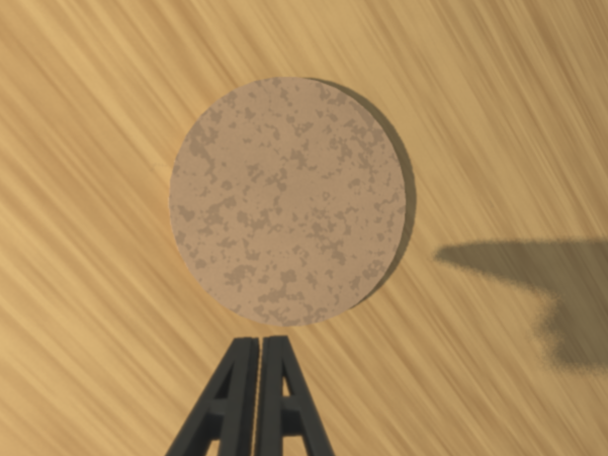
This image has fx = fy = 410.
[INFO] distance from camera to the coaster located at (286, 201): 14 centimeters.
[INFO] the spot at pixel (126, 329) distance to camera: 13 centimeters.
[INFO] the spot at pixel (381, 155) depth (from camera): 16 centimeters.
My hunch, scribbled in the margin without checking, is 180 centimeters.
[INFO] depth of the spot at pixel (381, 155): 16 centimeters.
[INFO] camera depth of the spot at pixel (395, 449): 17 centimeters.
